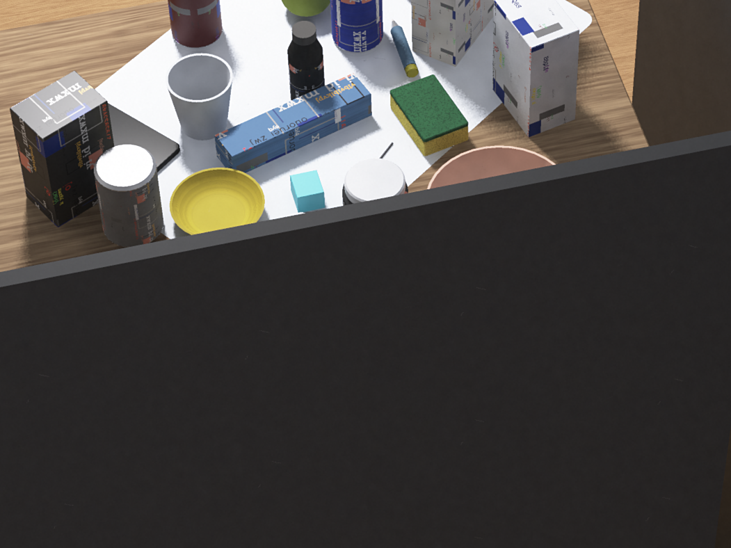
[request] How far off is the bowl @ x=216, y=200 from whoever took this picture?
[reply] 3.19 m
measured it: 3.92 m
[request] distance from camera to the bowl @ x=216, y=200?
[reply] 3.92 m
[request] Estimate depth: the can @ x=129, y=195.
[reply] 3.78 m
